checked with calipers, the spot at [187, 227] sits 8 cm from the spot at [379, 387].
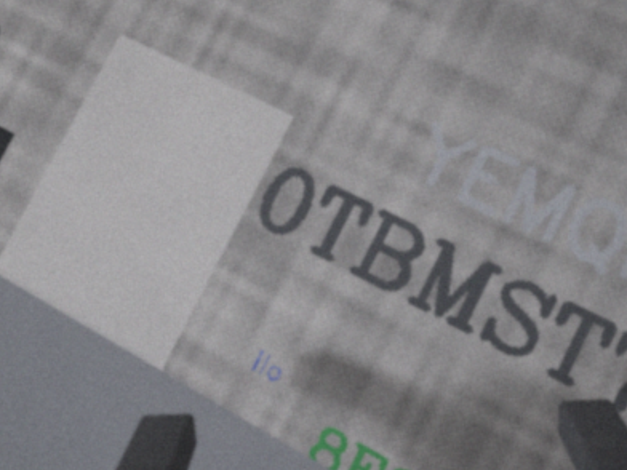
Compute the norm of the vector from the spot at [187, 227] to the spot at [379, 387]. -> That's given as 8 cm.
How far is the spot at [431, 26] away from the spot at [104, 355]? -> I get 101.2 cm.
